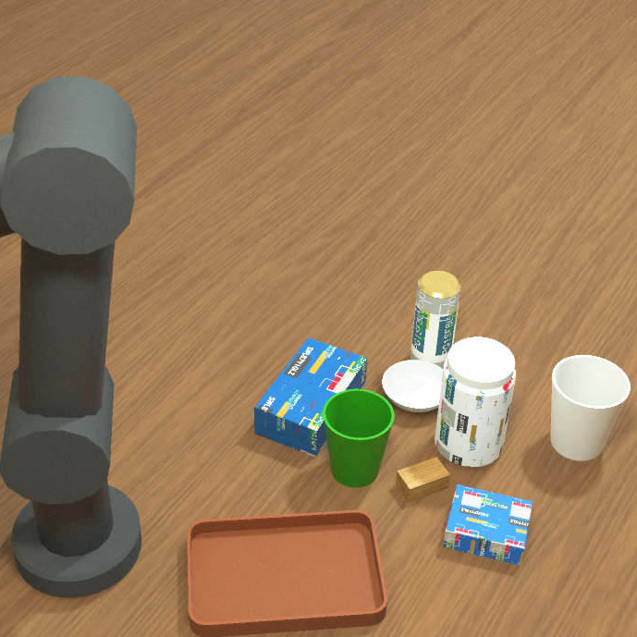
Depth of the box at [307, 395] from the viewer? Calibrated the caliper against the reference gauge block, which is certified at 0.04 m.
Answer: About 1.37 m
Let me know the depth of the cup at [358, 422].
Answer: About 1.33 m
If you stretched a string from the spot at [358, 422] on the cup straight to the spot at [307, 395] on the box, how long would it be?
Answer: About 0.07 m
